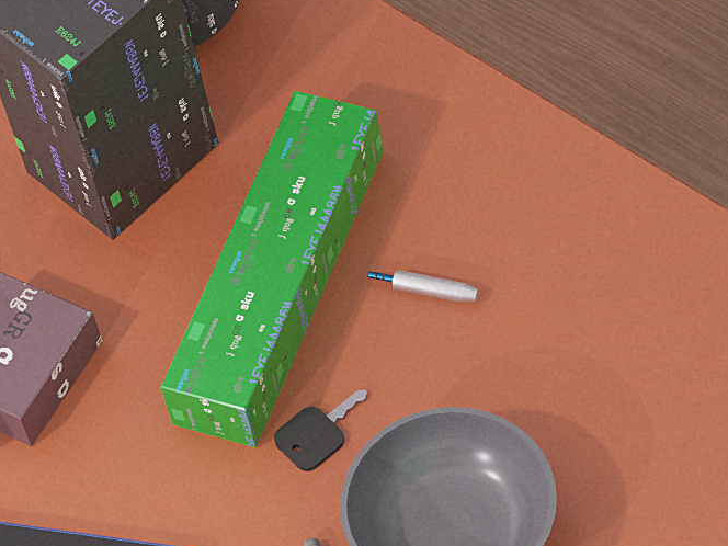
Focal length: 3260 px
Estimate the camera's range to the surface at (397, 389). 1.6 m.
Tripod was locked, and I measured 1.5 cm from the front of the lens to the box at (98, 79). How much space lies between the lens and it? Roughly 1.5 m. The 1.5 cm figure must have the wrong number or unit.
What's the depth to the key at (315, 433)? 1.6 m.
